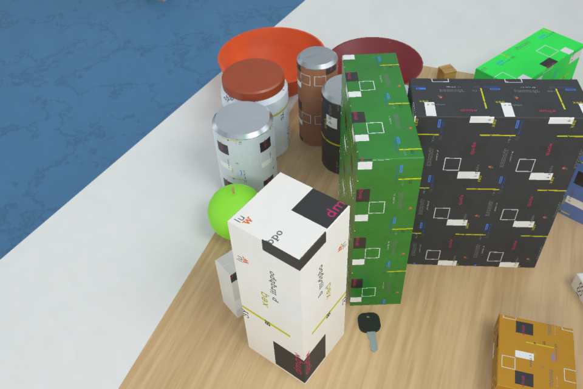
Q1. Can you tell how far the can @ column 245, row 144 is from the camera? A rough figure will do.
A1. 68cm

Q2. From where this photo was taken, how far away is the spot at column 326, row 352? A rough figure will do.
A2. 58cm

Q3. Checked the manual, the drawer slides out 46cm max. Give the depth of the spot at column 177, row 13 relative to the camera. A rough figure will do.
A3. 274cm

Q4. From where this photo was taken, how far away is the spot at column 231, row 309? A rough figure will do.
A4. 63cm

